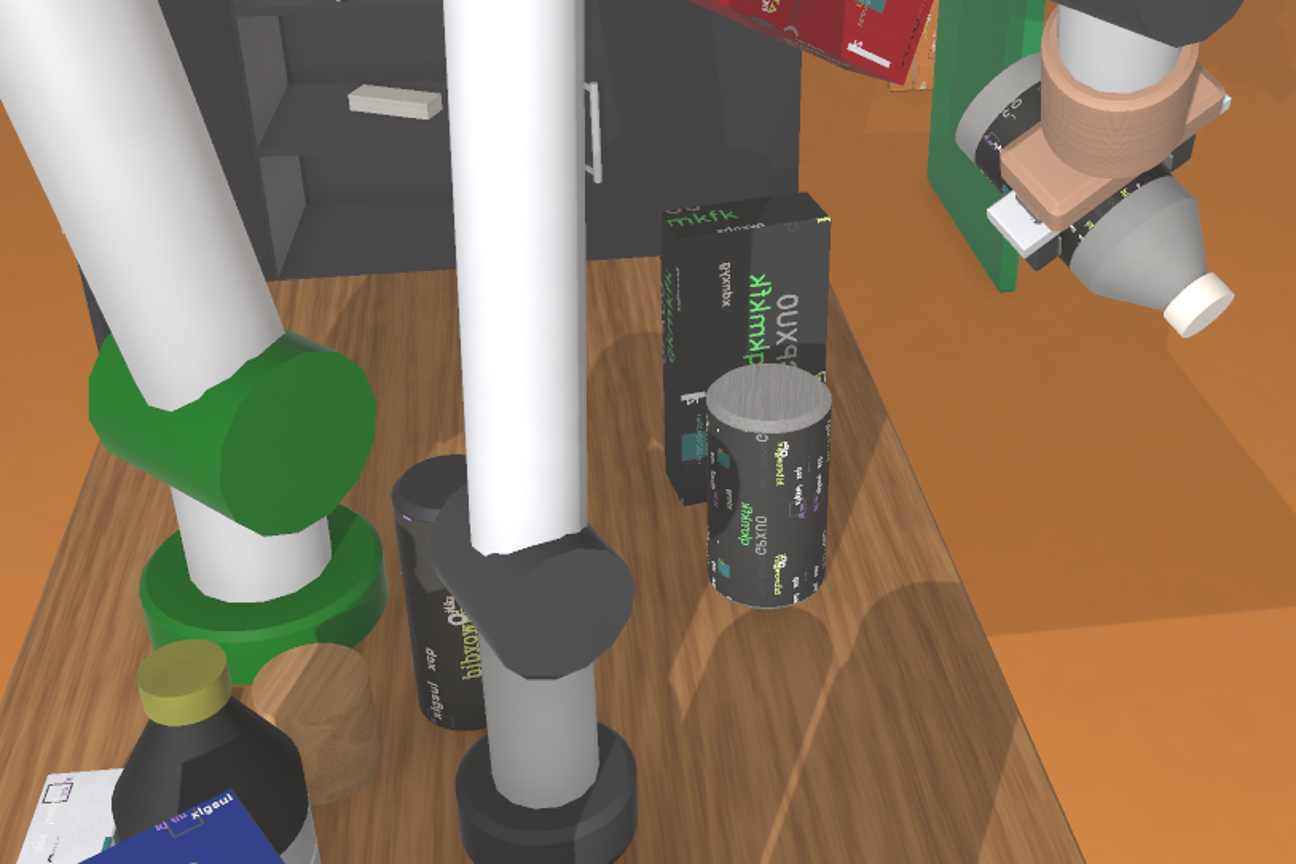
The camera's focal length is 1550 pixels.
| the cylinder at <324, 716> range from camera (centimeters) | 70 |
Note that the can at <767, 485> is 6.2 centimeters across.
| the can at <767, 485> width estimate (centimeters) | 6.2 |
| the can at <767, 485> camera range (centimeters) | 77.8 |
